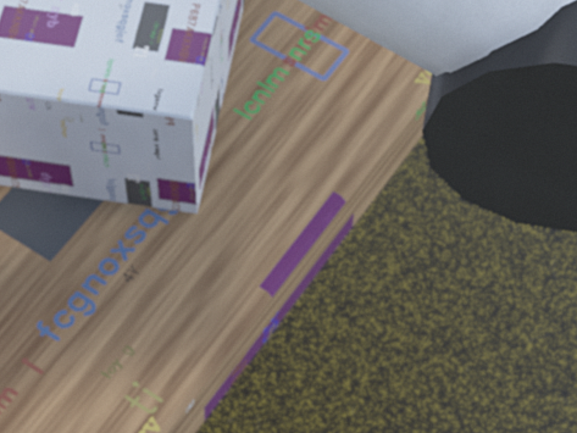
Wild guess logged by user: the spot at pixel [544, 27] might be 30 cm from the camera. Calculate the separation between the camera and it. Approx. 31 cm
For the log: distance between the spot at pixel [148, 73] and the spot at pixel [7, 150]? Approx. 6 cm
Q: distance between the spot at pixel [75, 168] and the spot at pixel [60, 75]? Approx. 4 cm
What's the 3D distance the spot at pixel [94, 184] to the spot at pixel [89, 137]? Approx. 3 cm
